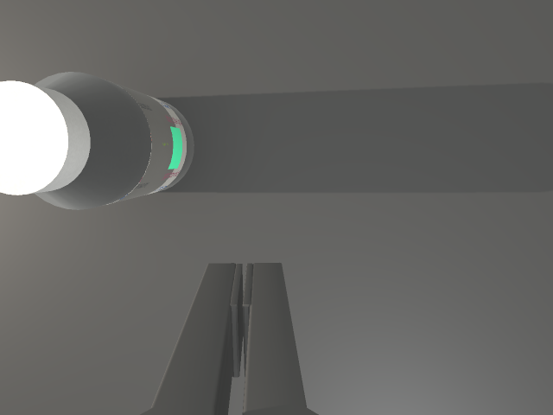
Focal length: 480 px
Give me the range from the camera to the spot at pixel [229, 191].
Estimated at 23.5 cm.
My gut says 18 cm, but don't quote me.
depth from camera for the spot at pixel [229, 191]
23.5 cm from the camera.
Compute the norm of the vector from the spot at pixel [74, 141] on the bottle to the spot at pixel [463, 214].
Around 17.5 cm.
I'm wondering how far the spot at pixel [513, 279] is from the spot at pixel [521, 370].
Looks like 4.5 cm.
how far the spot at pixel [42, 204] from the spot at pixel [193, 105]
Approximately 9.2 cm.
